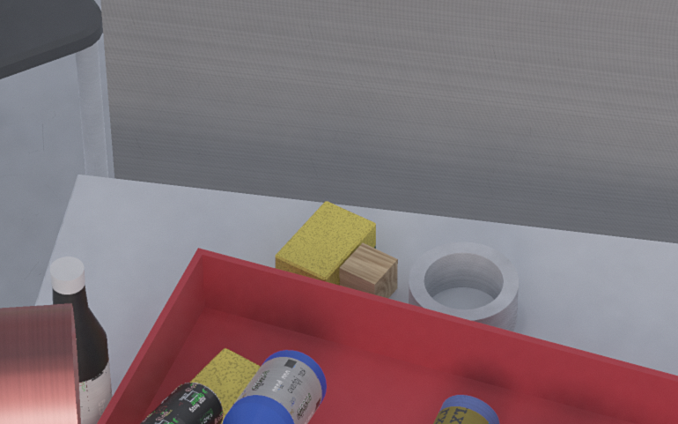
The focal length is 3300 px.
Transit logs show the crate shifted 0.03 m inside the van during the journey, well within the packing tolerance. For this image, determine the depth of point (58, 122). approx. 4.49 m
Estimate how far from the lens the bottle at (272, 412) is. approx. 2.93 m
